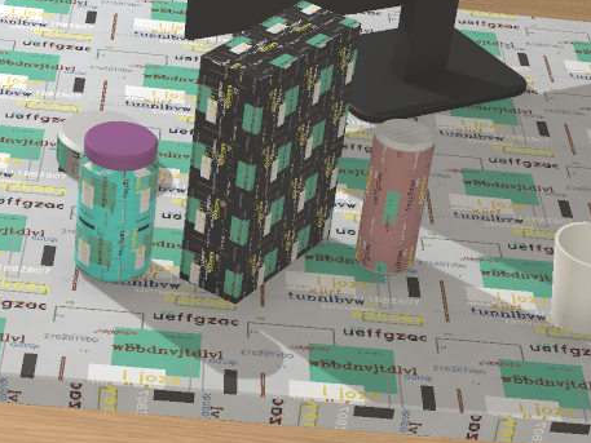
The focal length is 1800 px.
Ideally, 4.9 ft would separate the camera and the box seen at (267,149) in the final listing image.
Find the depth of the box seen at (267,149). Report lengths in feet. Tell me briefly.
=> Estimated at 4.8 ft.
